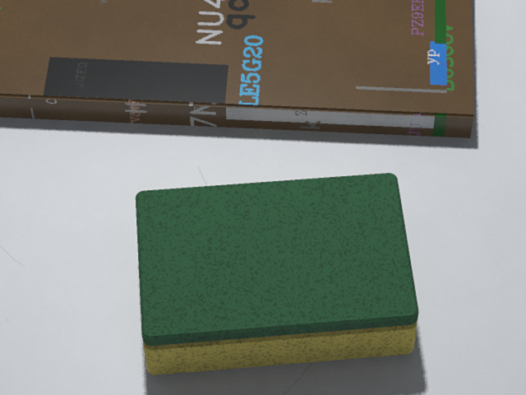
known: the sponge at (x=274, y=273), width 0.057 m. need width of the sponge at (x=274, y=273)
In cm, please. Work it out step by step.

True size = 5.7 cm (your figure)
So the width is 5.7 cm.
